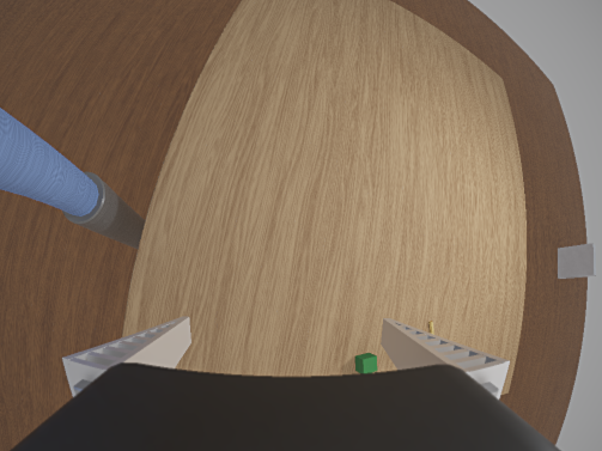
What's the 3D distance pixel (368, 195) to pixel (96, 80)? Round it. around 61 in
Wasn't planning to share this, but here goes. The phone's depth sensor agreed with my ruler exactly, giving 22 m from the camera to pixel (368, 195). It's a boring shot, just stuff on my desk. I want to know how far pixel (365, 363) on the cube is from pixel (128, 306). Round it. around 16 in
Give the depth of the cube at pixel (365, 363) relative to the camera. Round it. around 18 in
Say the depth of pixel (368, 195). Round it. It looks closer to 22 in, so I'd double-check that 22 m.
